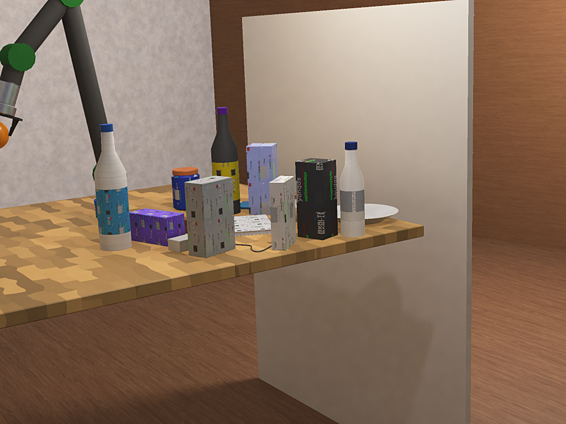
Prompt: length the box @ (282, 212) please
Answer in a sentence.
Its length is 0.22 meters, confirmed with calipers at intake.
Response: It's 0.22 meters long.

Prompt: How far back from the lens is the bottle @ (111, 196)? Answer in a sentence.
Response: The camera is 2.54 meters from the bottle @ (111, 196).

